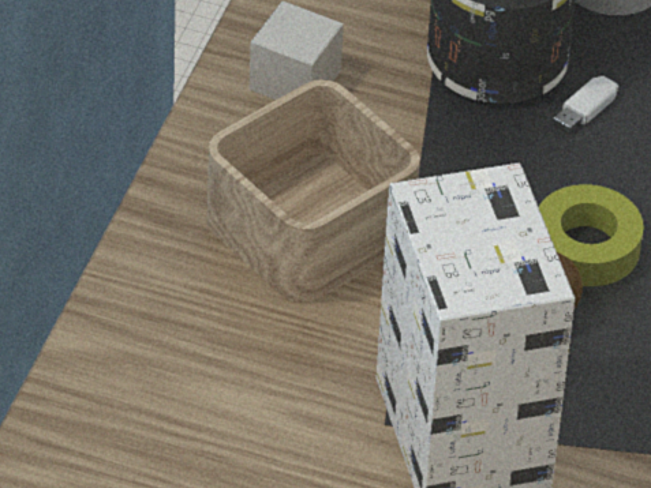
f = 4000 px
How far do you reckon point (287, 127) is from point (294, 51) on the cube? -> Around 0.2 feet
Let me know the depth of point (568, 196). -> Around 7.3 feet
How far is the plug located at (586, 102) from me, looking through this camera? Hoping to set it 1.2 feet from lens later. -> Around 7.6 feet
